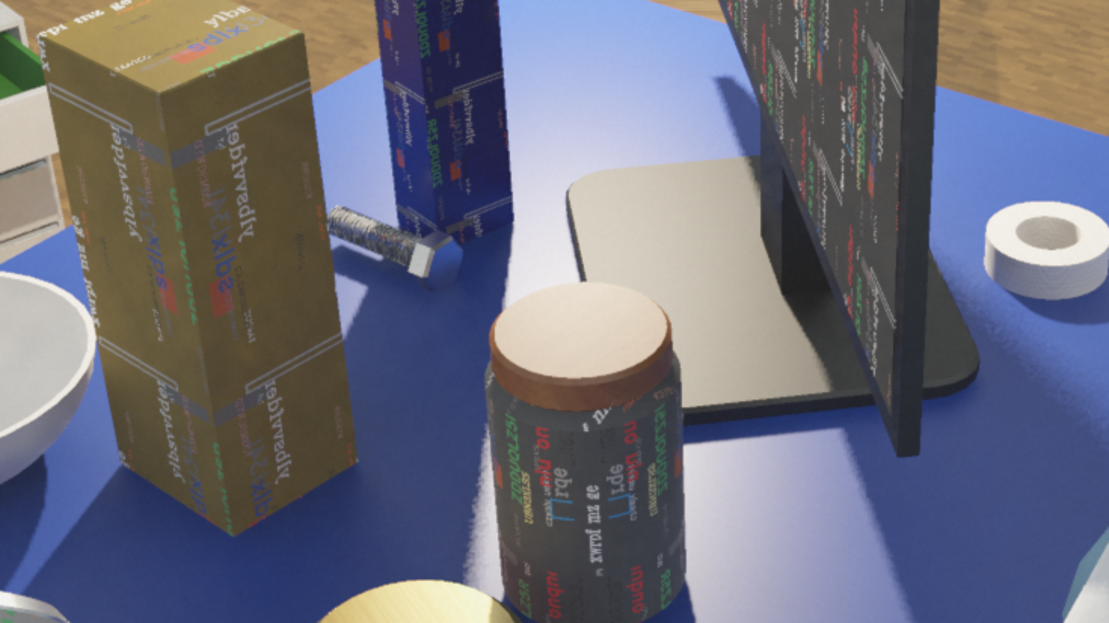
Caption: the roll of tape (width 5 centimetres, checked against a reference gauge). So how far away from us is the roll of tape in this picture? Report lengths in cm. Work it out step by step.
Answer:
True span = 5.0 cm (from the question)
Edge pixels: (986, 250), (1108, 250)
Span in pixels = 1108 - 986 = 122 px
Focal length ≈ 2160 px
Distance from the camera = focal length × true span / span in pixels = 2160 × 5.0 / 122 = 88.5 cm
